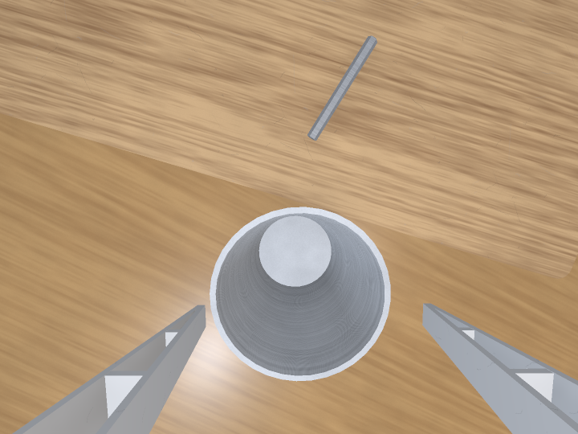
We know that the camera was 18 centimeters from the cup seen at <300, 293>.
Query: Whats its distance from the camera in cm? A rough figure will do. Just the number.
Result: 18
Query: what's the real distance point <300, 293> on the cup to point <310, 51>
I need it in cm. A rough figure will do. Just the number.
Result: 13
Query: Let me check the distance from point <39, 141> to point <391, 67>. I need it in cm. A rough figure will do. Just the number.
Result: 20
